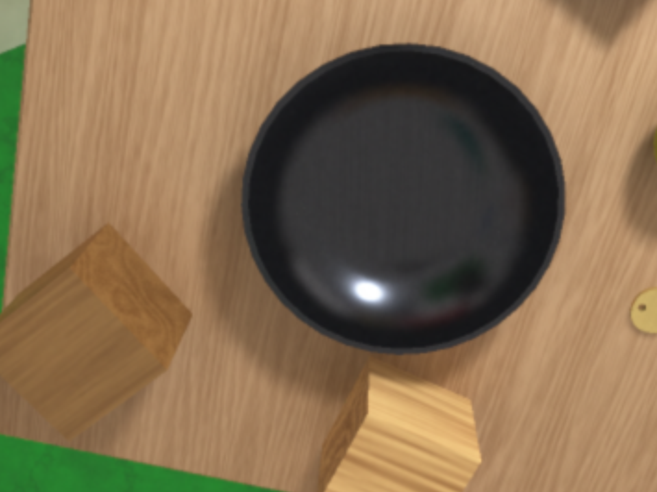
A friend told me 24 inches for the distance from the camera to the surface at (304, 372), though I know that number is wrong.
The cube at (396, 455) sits 16.3 inches from the camera.
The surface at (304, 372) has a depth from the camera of 18.3 inches.
